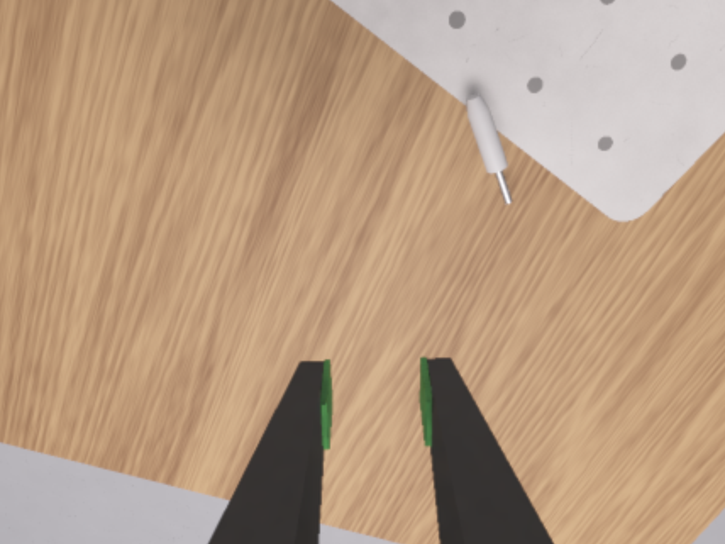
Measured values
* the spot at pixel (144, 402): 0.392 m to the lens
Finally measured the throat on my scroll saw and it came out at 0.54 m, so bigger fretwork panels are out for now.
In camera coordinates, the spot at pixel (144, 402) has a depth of 0.392 m.
